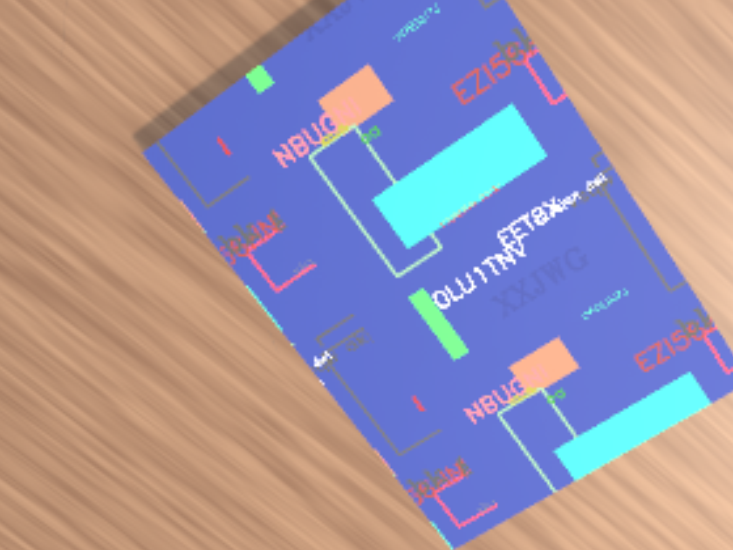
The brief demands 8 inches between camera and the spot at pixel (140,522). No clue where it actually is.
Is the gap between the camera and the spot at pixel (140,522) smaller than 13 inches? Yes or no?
no
